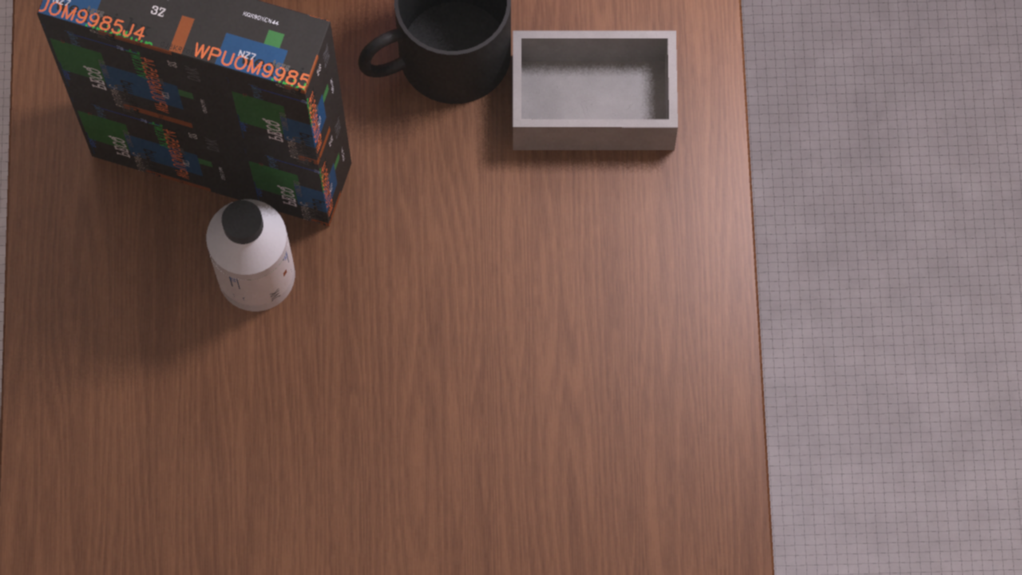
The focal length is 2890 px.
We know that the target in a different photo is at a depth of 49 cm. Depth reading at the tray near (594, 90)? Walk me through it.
True size: about 12.7 cm
Edges: (512, 90), (676, 90)
Size in the image = 676 - 512 = 164 px
Distance = focal length * true size / size in the image = 2890 * 12.7 / 164 = 223.8 cm
